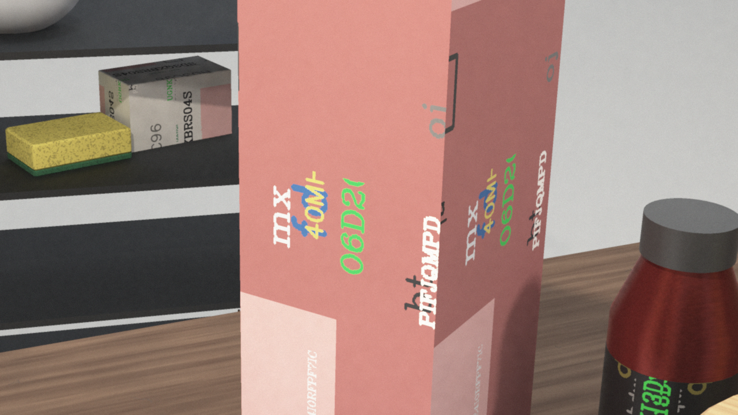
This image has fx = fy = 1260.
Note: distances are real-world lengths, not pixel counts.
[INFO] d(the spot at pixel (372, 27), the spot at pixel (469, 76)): 30 millimetres
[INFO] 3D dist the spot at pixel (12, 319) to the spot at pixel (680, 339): 986 millimetres
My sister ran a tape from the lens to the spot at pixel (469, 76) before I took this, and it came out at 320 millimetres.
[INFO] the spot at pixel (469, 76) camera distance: 320 millimetres
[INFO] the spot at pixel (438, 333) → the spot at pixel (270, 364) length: 58 millimetres
